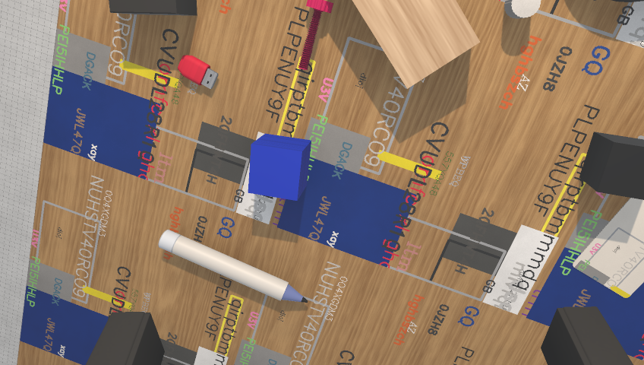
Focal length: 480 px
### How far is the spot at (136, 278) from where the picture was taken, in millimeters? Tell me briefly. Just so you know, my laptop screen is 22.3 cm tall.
Somewhere near 464 millimetres.

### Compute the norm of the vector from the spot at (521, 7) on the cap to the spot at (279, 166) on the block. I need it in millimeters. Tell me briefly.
I get 201 millimetres.

